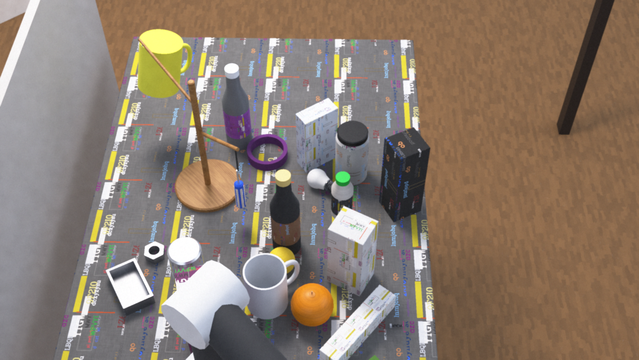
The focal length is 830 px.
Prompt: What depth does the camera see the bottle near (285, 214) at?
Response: 1.63 m

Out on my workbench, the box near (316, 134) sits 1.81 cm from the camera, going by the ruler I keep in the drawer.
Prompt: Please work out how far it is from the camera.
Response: It looks closer to 1.81 m, so I'd double-check that 1.81 cm.

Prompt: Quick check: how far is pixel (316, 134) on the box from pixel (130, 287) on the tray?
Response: 0.51 m

